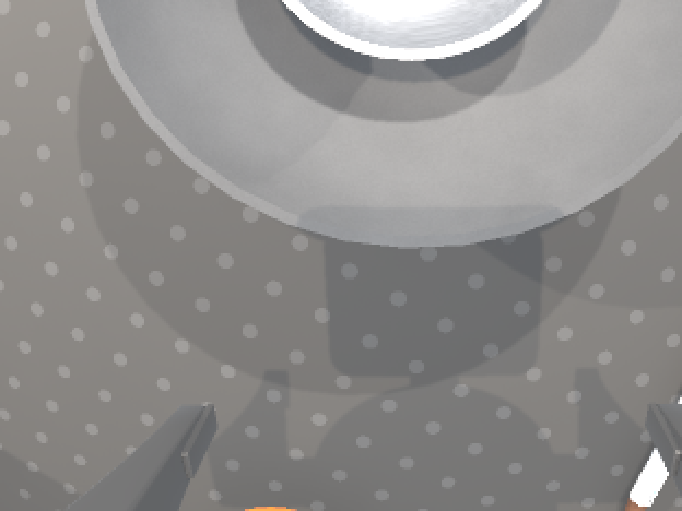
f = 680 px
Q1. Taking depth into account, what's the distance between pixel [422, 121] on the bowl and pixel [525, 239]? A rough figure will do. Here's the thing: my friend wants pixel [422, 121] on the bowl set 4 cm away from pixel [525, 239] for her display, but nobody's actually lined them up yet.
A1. 5 cm

